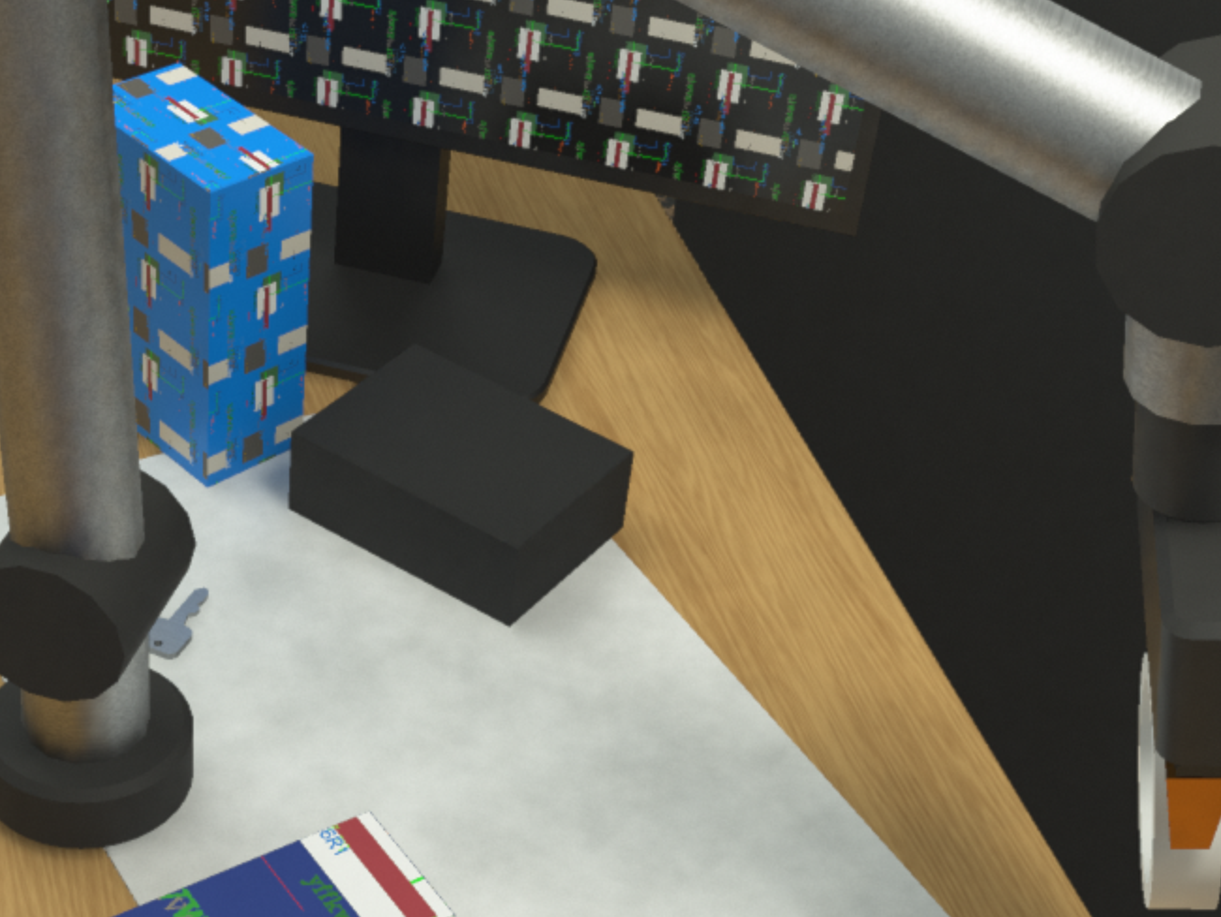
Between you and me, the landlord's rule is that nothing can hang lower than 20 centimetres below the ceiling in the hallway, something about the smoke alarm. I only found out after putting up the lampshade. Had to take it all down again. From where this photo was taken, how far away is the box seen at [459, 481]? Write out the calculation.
True span ≈ 14.8 cm
Opposite edges: (318, 412), (593, 550)
Apparent span = √((593 − 318)² + (550 − 412)²) = 308 px
Focal length ≈ 2450 px
Distance = focal length × true span / apparent span = 2450 × 14.8 / 308 = 117.7 cm
